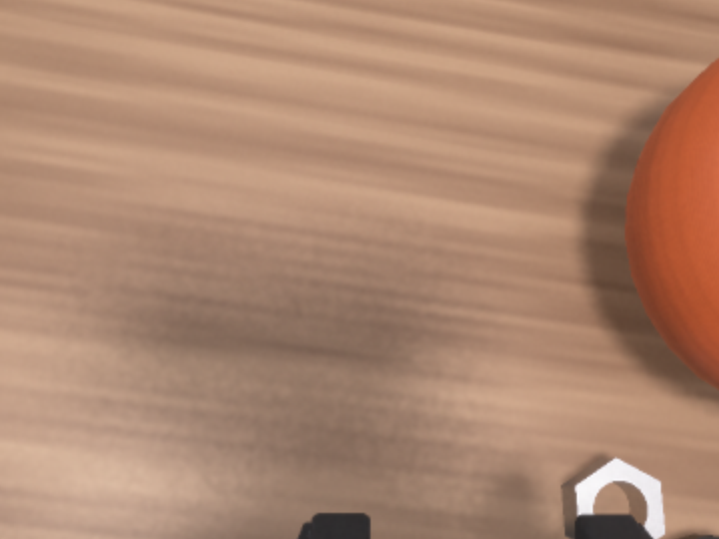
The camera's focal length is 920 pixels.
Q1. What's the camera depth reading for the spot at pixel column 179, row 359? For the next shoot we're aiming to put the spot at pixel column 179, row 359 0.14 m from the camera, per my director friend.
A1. 0.169 m

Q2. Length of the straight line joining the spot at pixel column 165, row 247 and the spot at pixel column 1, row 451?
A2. 0.046 m

